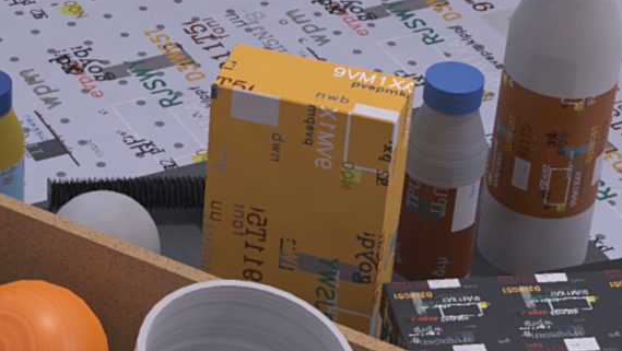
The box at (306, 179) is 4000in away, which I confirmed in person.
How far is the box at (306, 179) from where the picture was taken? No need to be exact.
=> 4000in can't be right. It looks like about 41in.
